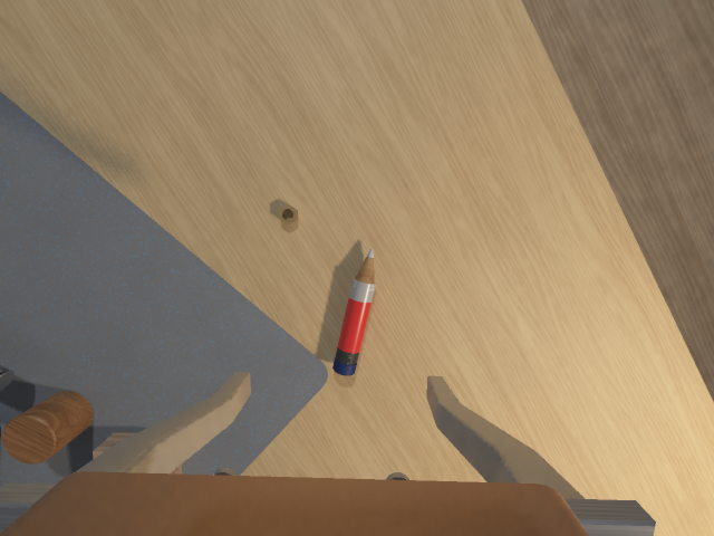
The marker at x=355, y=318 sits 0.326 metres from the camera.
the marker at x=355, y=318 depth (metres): 0.326
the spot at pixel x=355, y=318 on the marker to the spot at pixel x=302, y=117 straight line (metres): 0.196
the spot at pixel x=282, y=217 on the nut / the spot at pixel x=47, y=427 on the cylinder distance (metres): 0.284
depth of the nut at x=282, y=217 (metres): 0.326
